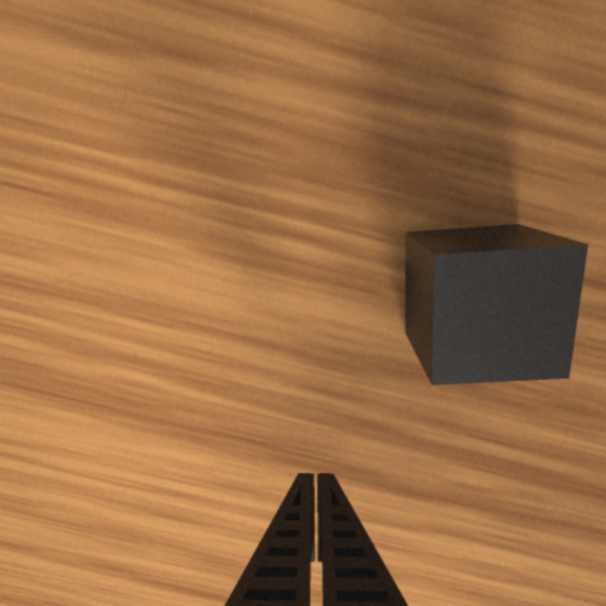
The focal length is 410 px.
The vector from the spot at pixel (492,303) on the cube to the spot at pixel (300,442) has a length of 8 cm.
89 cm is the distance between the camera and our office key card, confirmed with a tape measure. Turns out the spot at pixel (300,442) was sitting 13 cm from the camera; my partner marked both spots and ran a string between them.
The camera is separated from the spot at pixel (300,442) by 13 cm.
